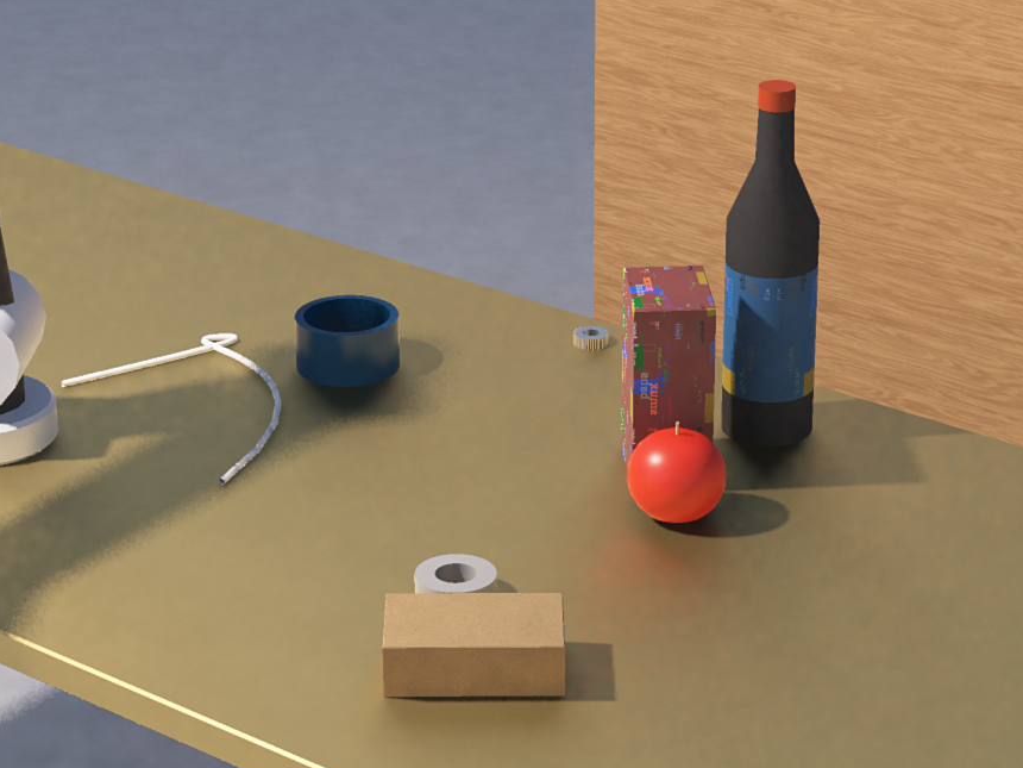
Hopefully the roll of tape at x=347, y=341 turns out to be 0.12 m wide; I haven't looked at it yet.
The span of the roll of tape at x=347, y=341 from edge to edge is 0.09 m.
